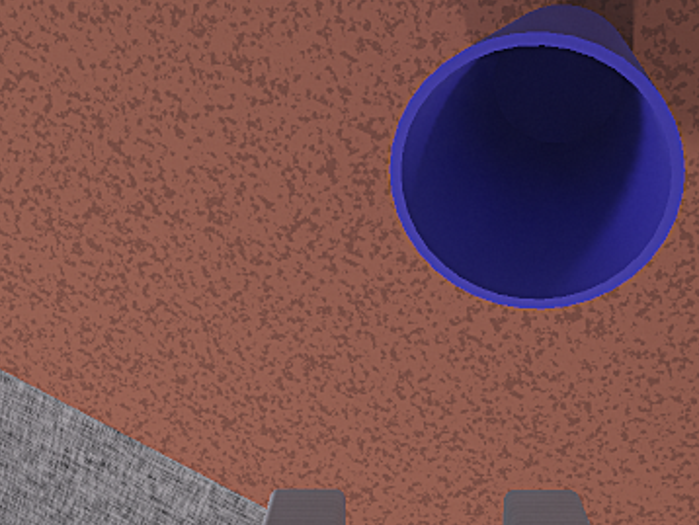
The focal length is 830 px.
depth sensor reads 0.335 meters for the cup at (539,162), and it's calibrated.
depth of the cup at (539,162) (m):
0.335
